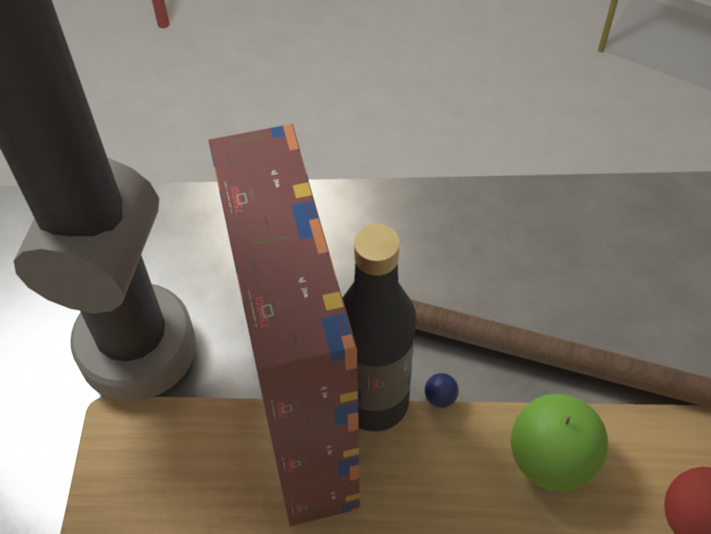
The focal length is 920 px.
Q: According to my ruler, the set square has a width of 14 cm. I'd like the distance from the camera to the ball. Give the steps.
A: Actual size ≈ 2.9 cm
Endpoints: (429, 402), (453, 378)
Size in the image = √((453 - 429)² + (402 - 378)²) = 34 px
Distance = focal length · actual size / size in the image = 920 · 2.9 / 34 = 78.5 cm
